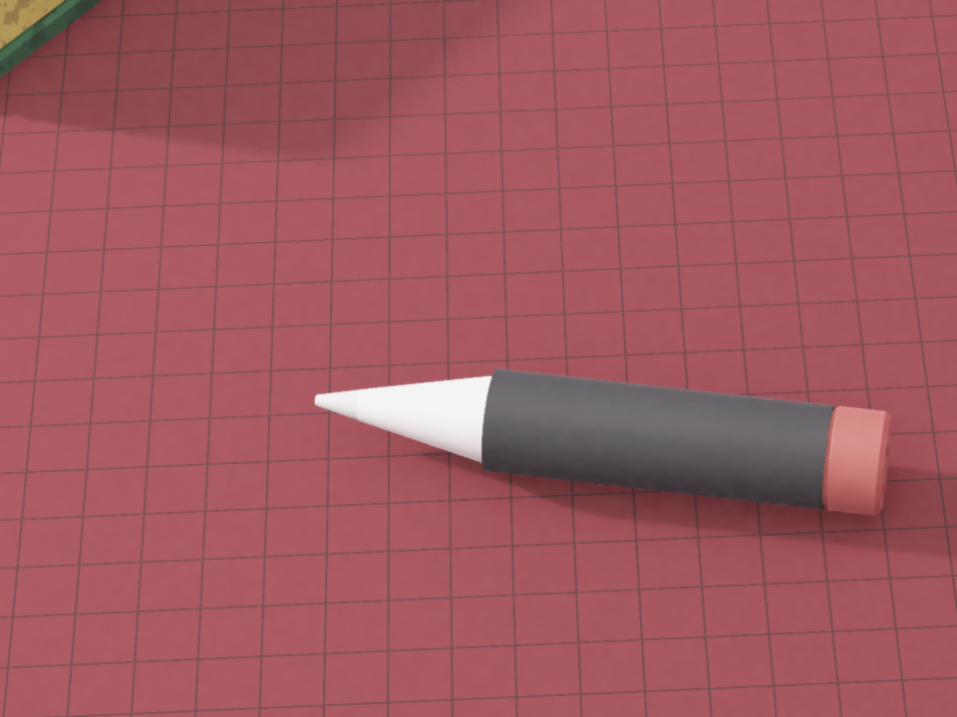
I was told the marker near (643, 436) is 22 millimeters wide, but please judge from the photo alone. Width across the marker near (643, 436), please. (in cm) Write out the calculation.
Depth ≈ 61.4 cm
Opposite edges: (596, 483), (607, 380)
Span in the image = sqrt((607 - 596)^2 + (483 - 380)^2) = 104 px
Focal length ≈ 3440 px
True span = depth * span in the image / focal length = 61.4 * 104 / 3440 = 1.9 cm
